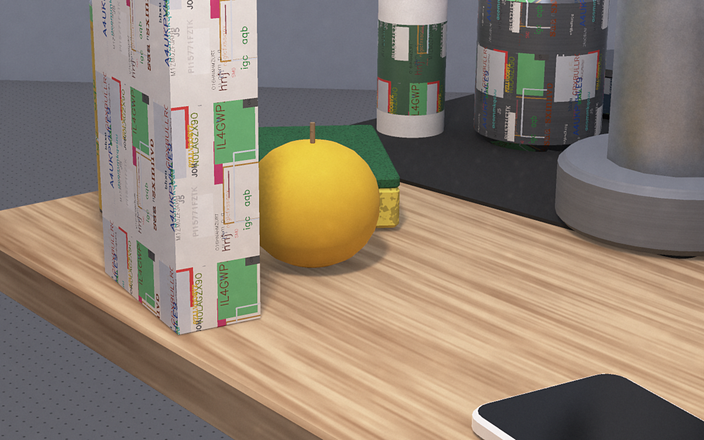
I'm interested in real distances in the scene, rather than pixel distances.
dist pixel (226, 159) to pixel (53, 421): 152.5 cm
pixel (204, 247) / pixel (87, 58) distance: 359.4 cm
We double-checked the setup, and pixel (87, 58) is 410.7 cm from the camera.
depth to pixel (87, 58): 410.7 cm
